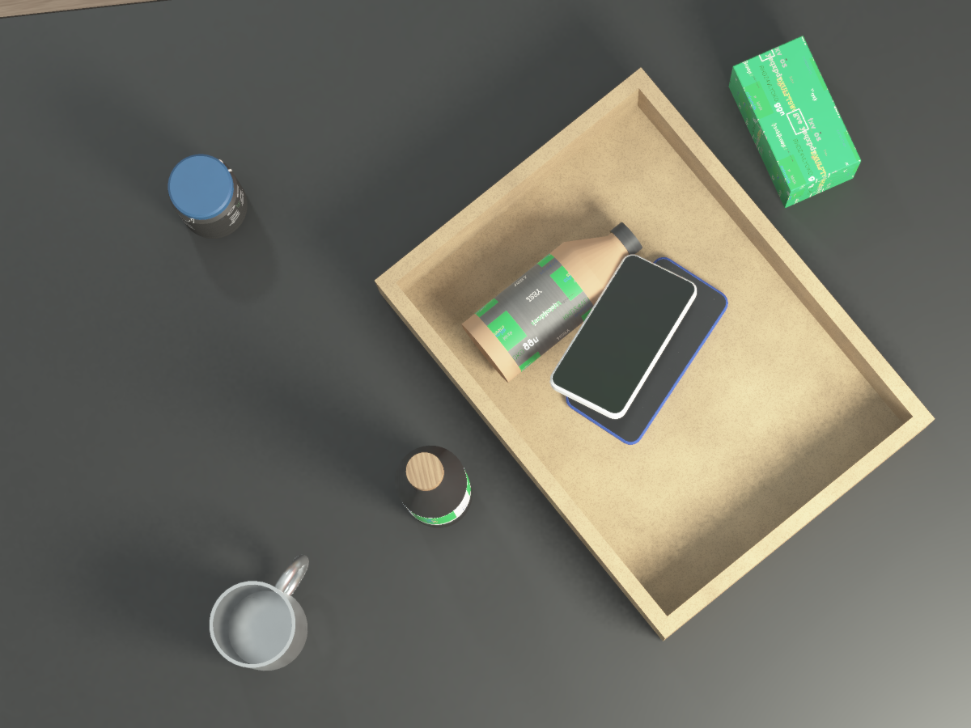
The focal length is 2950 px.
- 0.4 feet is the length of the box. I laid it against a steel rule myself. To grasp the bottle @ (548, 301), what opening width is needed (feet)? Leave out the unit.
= 0.2
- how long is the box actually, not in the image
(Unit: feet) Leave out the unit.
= 0.4
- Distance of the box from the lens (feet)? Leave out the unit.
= 7.8
